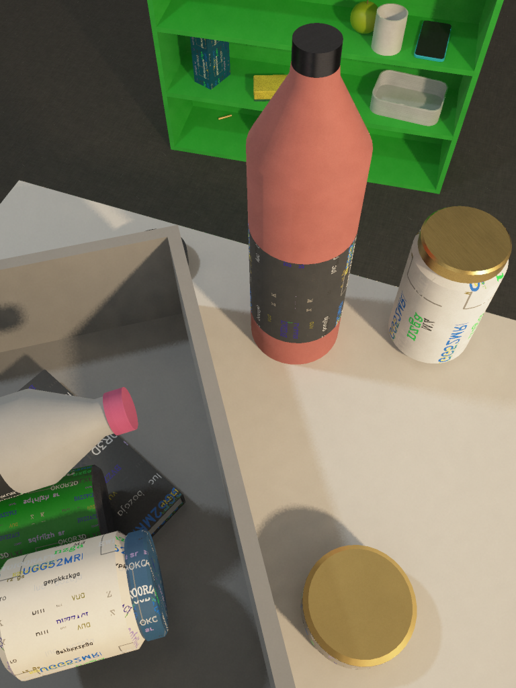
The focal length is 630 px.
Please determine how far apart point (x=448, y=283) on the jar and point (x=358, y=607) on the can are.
26 centimeters
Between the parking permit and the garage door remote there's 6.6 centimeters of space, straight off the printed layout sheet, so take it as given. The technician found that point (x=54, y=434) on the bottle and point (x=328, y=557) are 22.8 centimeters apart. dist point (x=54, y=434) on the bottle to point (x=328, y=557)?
22.8 centimeters
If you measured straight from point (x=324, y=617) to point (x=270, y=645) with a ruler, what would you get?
9.8 centimeters
